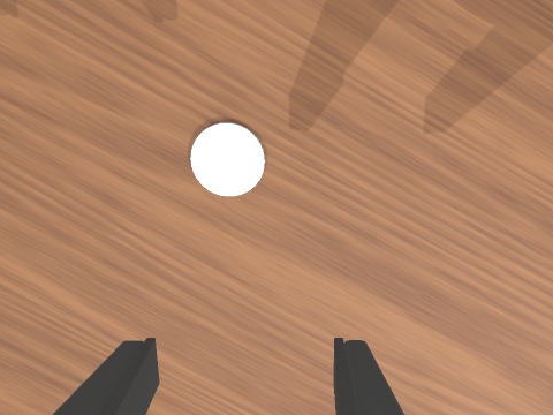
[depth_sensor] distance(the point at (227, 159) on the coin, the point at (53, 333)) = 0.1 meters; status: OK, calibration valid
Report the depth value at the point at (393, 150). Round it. 0.18 meters from the camera.
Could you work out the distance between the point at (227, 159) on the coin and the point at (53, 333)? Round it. The answer is 0.1 meters.
